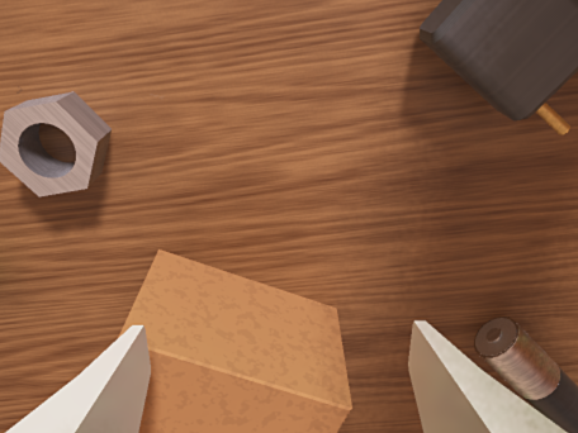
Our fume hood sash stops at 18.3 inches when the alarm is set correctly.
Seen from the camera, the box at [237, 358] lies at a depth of 6.9 inches.
